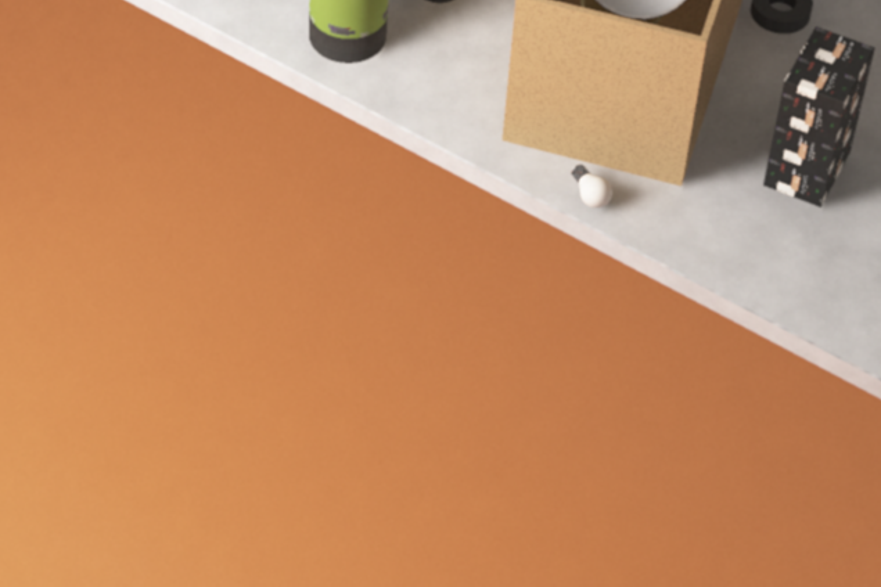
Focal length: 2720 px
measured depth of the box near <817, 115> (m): 2.81
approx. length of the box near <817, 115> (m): 0.19
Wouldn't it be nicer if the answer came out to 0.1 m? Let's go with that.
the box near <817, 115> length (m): 0.19
